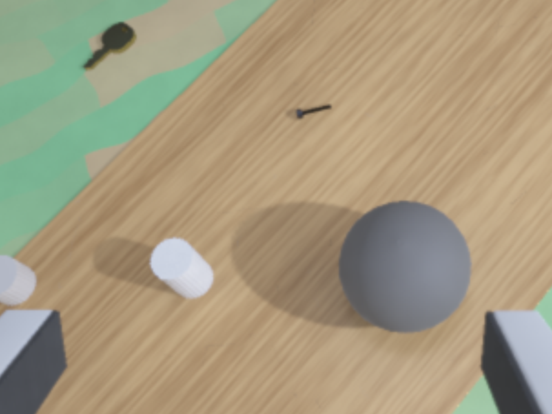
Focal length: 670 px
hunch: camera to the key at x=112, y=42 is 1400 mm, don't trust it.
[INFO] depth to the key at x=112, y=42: 413 mm
